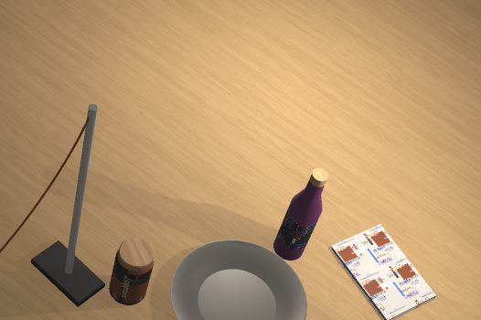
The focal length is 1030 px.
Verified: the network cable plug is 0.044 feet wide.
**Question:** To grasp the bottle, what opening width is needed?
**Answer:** 0.2 feet

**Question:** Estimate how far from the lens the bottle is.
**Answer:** 6.2 feet

